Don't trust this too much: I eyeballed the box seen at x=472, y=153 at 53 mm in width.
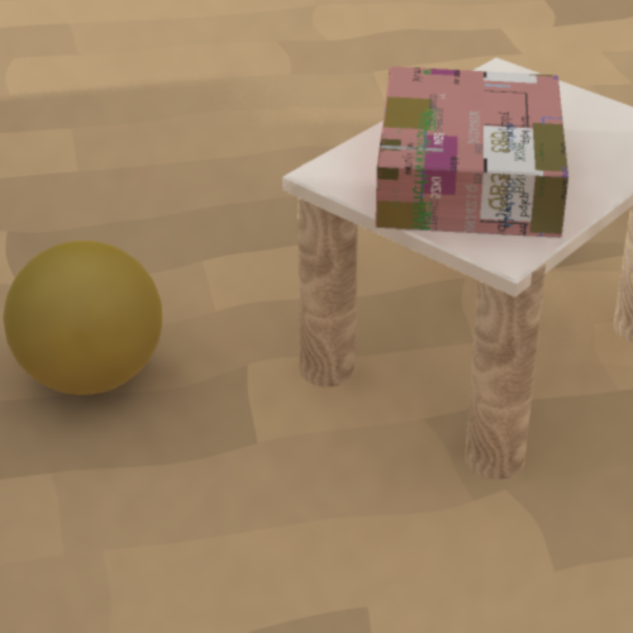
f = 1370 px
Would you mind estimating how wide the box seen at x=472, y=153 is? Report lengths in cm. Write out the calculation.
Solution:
Depth ~ 52.6 cm
Edges: (380, 146), (566, 156)
Span in pixels = sqrt((566 - 380)**2 + (156 - 146)**2) = 186 px
Actual span = depth * span in pixels / focal length = 52.6 * 186 / 1370 = 7.1 cm
